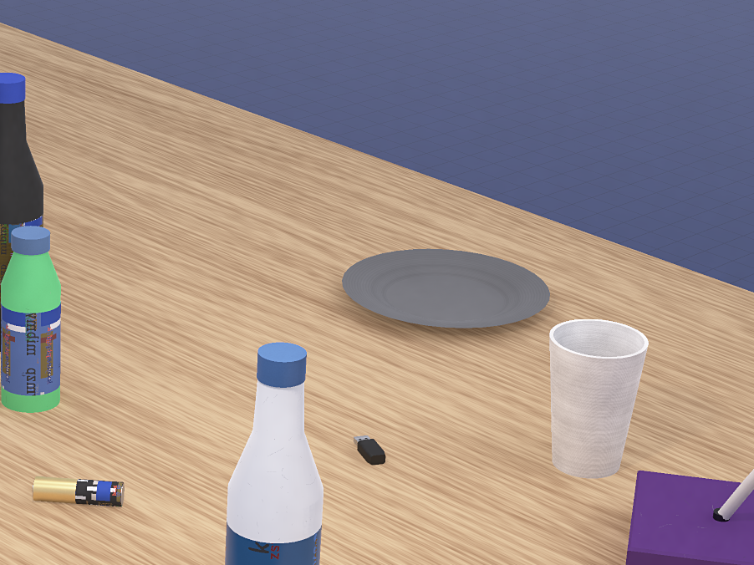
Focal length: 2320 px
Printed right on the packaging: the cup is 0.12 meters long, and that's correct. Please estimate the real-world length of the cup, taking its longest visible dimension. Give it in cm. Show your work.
Physical size ≈ 12.0 cm (from the question)
No estimate is needed, so the answer is 12.0 cm.
